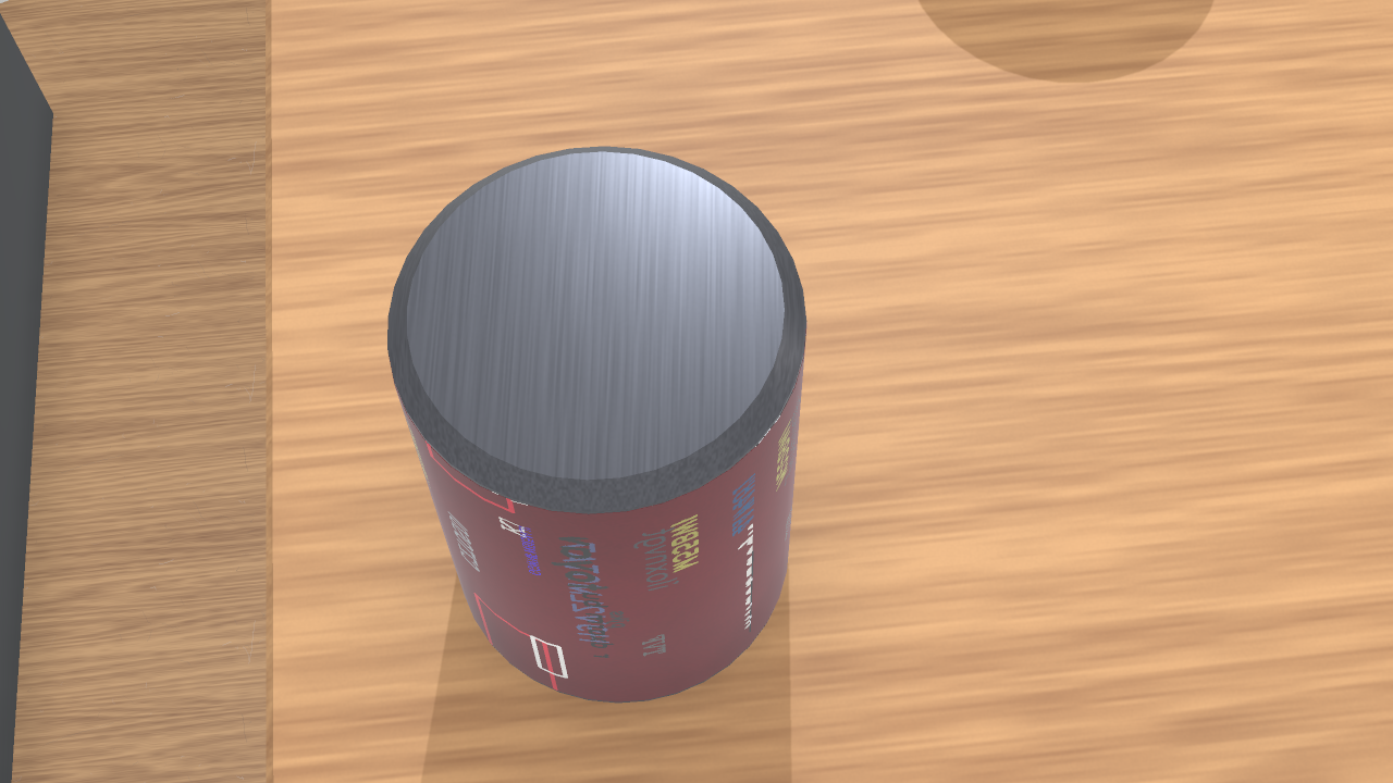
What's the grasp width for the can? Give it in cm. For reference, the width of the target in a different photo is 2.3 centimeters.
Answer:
7.1 centimeters, roughly.
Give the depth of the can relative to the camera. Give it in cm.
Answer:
Around 32.1 centimeters.
